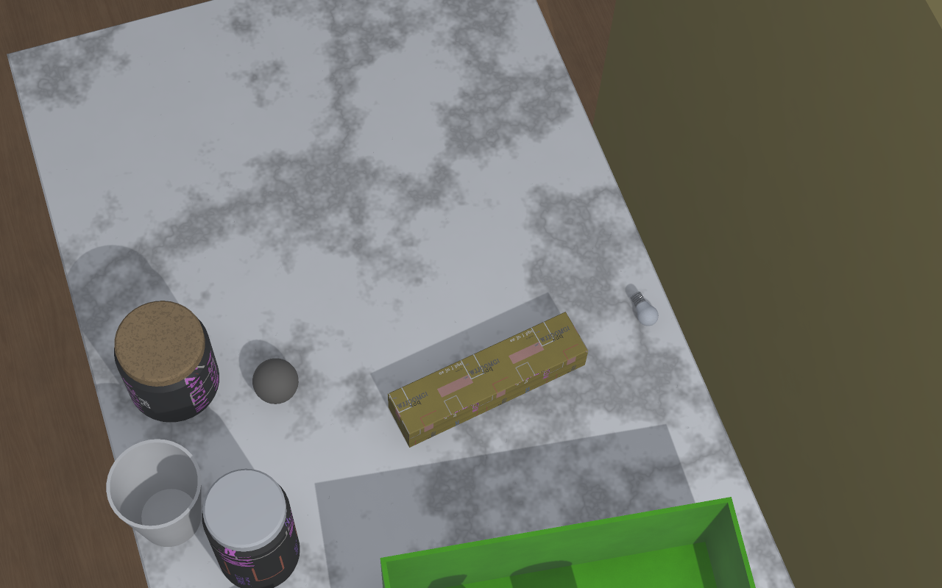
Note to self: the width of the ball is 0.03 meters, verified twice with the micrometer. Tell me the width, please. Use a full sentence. The width across the ball works out to 0.03 meters.
